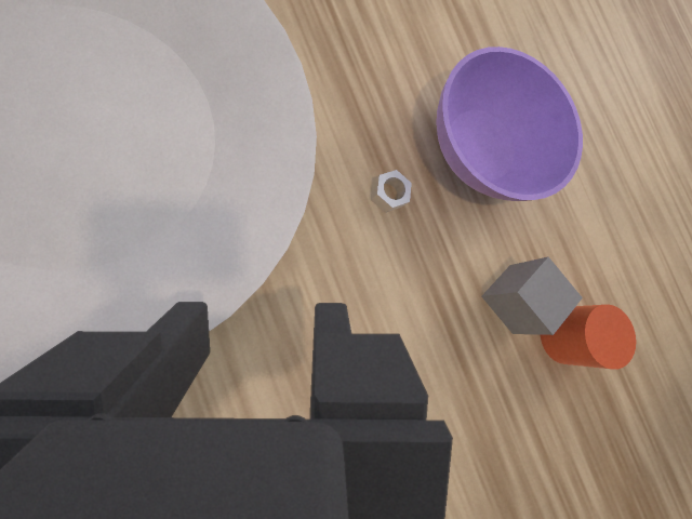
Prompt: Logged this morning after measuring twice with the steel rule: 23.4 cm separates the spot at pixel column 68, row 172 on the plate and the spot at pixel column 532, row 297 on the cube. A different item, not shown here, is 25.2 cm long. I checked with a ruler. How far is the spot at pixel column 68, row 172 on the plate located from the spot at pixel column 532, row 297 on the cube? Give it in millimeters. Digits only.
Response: 234

